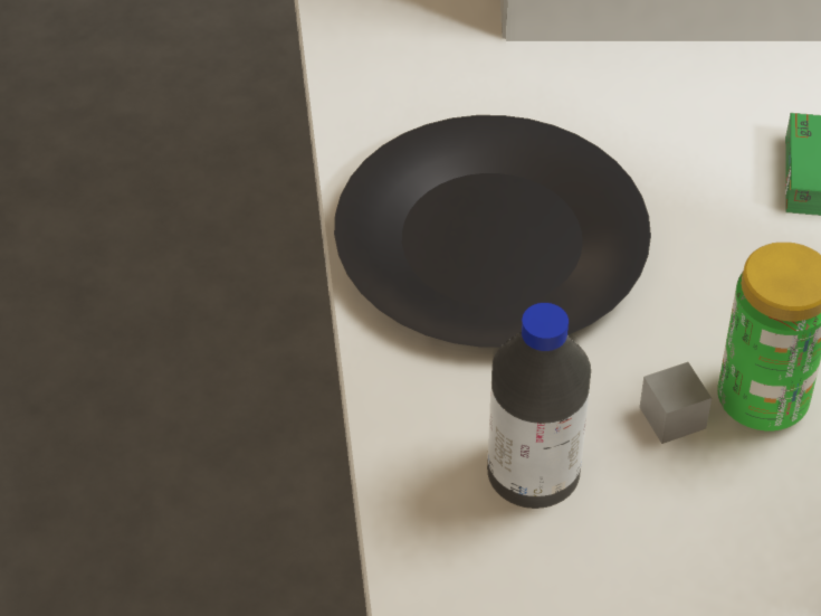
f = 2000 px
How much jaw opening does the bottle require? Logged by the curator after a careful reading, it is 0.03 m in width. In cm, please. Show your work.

True span ~ 3.0 cm (from the question)
Answer: 3.0 cm
